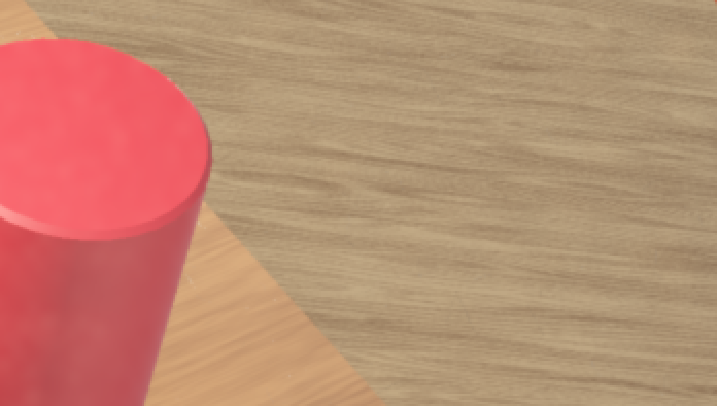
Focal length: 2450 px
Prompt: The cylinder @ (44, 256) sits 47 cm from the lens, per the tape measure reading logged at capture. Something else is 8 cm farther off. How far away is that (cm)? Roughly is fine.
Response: 55

